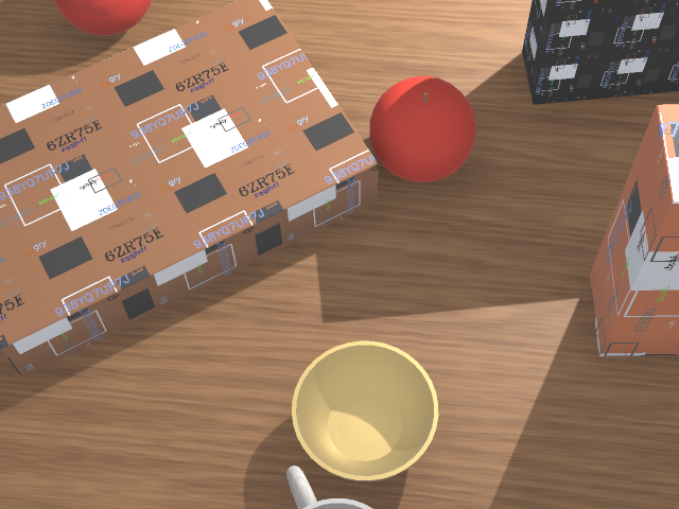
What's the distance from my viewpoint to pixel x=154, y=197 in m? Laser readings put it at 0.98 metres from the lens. 0.98 metres
